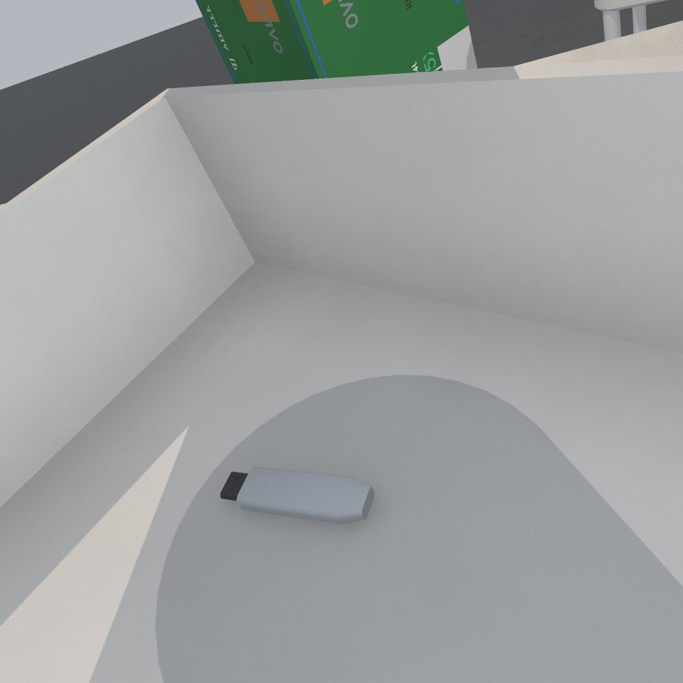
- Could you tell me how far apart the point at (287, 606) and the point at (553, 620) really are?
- About 0.058 m apart.
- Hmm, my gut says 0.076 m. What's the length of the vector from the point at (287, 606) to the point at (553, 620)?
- roughly 0.058 m
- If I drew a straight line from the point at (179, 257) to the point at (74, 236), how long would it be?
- I'd say 0.04 m.
